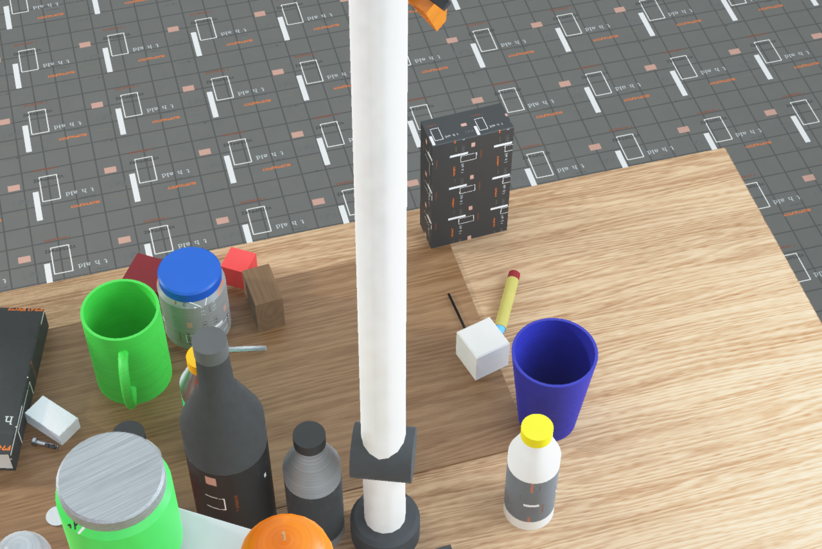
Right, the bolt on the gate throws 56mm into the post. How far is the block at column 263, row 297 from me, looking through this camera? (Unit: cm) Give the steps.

Actual size ≈ 3.7 cm
Opposite edges: (247, 302), (280, 293)
Size in pixels = √((280 - 247)² + (302 - 293)²) = 34 px
Focal length ≈ 1580 px
Distance = focal length × actual size / size in pixels = 1580 × 3.7 / 34 = 171.9 cm
